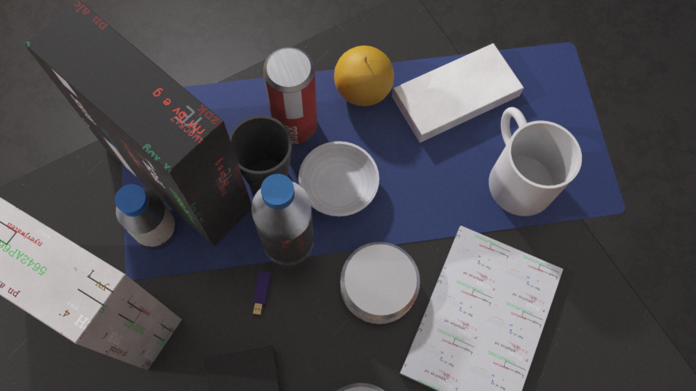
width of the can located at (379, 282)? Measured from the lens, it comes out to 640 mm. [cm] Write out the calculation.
Distance = 64.0 cm, as given
Edges: (344, 265), (415, 300)
Size in the image = √((415 - 344)² + (300 - 265)²) = 79 px
Focal length ≈ 660 px
Real size = distance · size in the image / focal length = 64.0 · 79 / 660 = 7.7 cm
